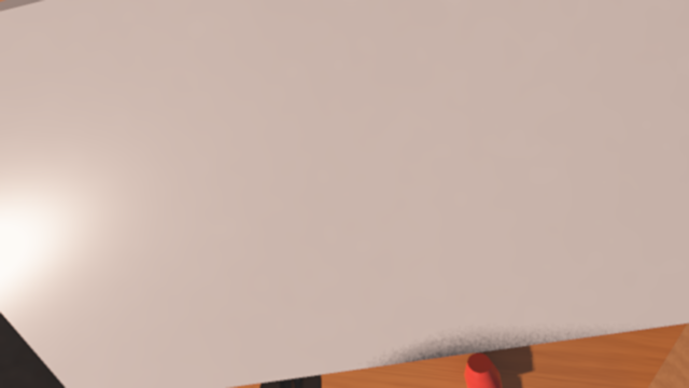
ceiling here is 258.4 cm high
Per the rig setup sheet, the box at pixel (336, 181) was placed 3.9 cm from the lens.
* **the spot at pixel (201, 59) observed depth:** 3.3 cm
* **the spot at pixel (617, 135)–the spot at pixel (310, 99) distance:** 3.4 cm
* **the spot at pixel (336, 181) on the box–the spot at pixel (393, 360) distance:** 3.2 cm
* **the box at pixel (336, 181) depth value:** 3.9 cm
